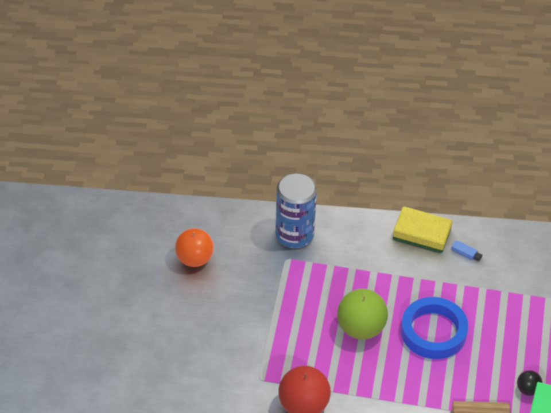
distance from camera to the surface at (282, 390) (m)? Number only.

2.48

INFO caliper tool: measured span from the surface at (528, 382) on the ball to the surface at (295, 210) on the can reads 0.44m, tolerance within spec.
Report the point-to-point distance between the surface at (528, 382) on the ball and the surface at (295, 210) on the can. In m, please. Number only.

0.44

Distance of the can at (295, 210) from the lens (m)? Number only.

2.51

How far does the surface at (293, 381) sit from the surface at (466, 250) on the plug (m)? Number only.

0.41

